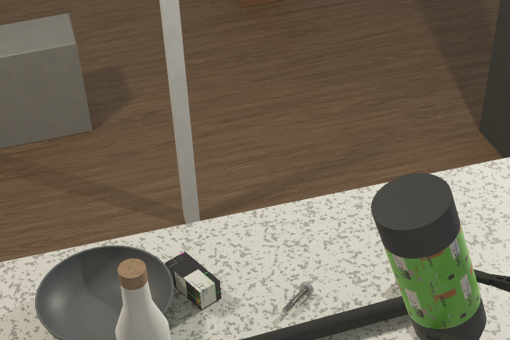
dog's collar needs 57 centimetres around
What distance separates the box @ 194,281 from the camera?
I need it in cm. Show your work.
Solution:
Physical size ≈ 8.7 cm
Opposite edges: (170, 259), (216, 301)
Apparent size = √((216 - 170)² + (301 - 259)²) = 62 px
Focal length ≈ 860 px
Distance from the camera = focal length · physical size / apparent size = 860 · 8.7 / 62 = 120.7 cm
